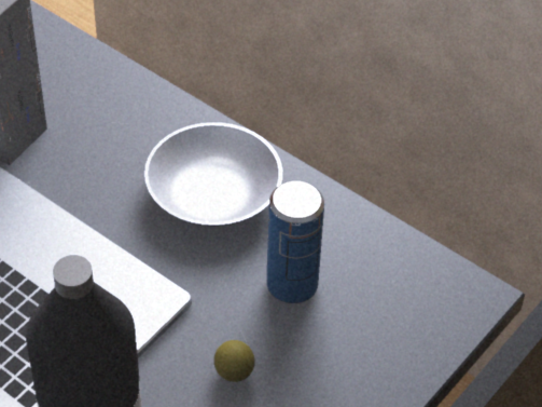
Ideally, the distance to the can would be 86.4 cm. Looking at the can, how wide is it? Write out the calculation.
Distance ≈ 128.4 cm
Endpoints: (268, 241), (320, 243)
Size in the image = √((320 - 268)² + (243 - 241)²) = 52 px
Focal length ≈ 1320 px
Actual size = distance · size in the image / focal length = 128.4 · 52 / 1320 = 5.1 cm
